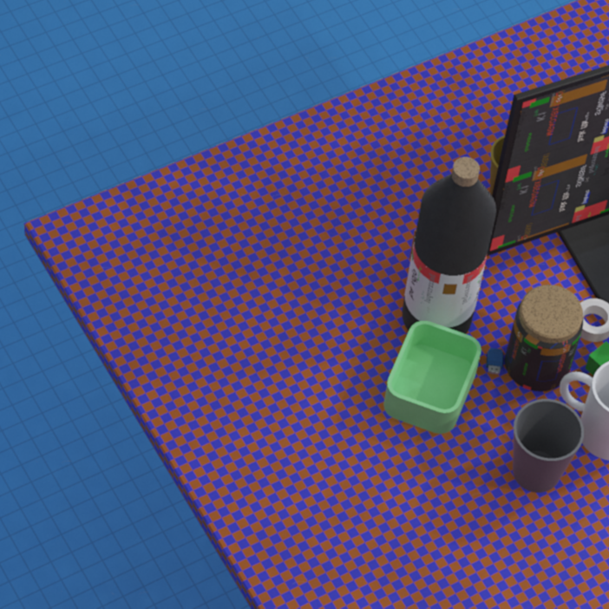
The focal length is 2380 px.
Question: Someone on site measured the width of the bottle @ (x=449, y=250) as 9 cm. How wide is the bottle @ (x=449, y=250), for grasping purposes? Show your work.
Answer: Physical size = 9.0 cm (from the question)
There's nothing to calculate: the width is 9.0 cm.
